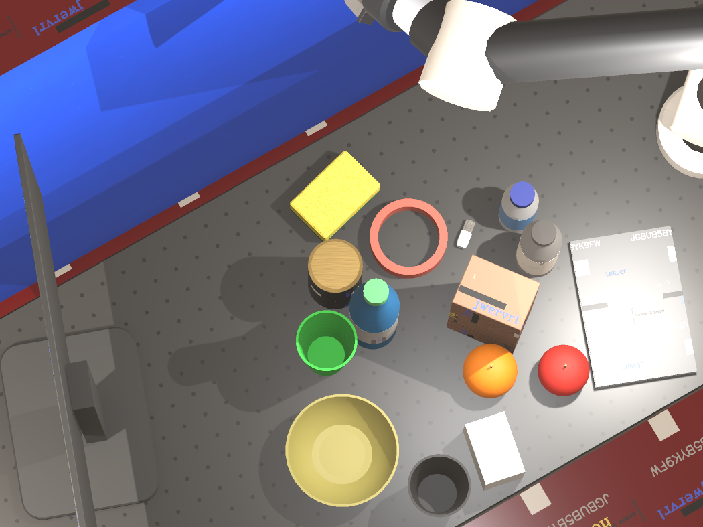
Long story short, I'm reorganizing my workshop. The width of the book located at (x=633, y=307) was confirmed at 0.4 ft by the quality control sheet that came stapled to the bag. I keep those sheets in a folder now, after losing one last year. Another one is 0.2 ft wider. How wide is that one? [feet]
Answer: 0.6 ft.
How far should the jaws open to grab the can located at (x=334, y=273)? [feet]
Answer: 0.2 ft.
